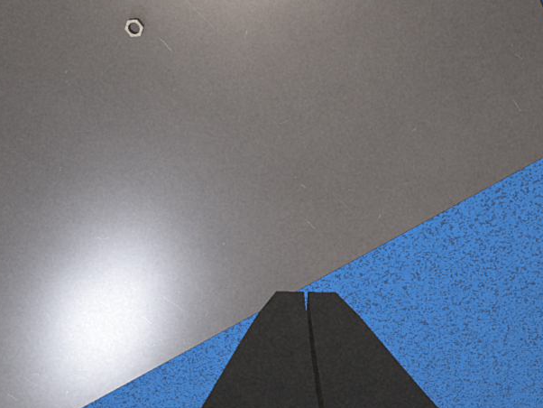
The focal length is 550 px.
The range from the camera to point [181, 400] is 1780 mm.
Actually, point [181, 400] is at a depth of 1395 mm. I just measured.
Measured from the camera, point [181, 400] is 1395 mm away.
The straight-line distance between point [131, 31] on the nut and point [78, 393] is 259 mm.
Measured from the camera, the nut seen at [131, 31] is 259 mm away.
